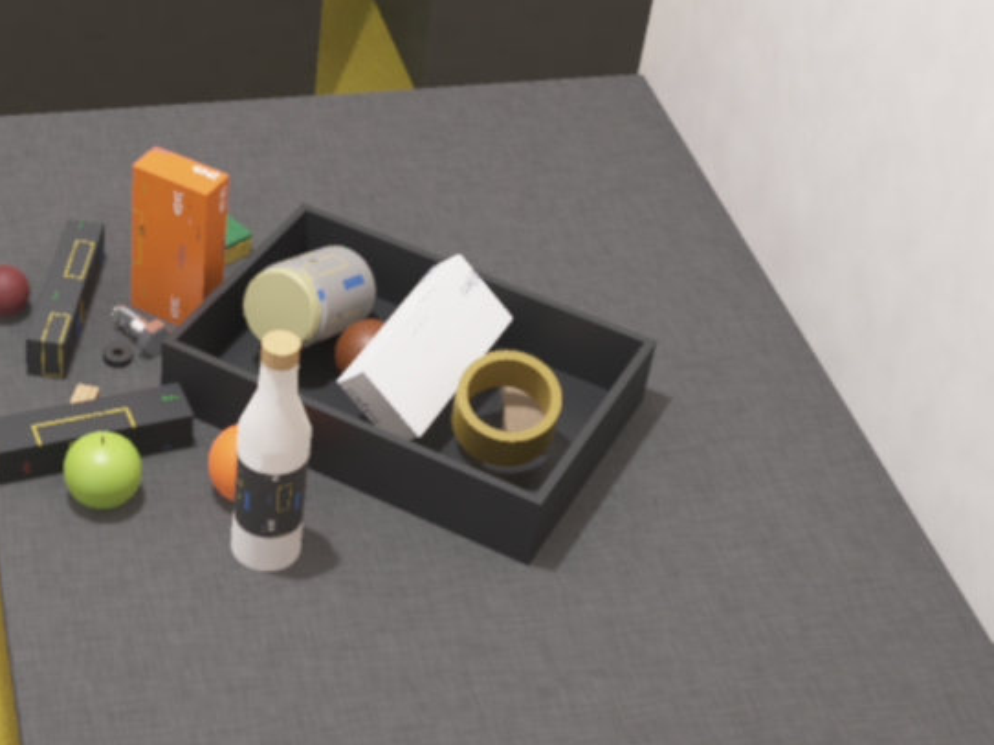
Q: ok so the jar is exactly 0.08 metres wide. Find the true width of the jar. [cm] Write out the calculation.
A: Real span = 8.0 cm (from the question)
No estimate is needed, so the answer is 8.0 cm.
